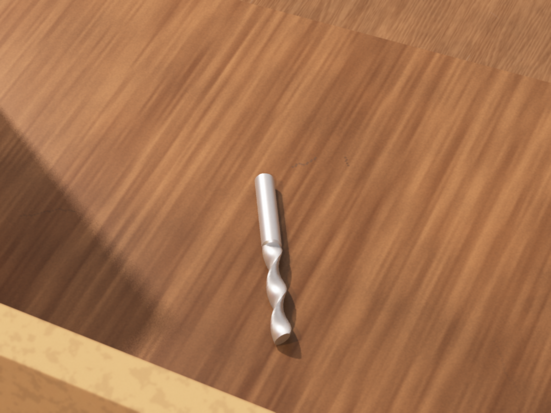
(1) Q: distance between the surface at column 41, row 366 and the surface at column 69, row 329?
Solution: 29.3 cm
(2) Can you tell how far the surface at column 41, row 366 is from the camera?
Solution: 23.4 cm
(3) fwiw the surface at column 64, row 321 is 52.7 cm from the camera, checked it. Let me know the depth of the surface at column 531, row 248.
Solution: 54.3 cm
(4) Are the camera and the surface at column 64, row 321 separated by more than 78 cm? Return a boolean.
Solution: False
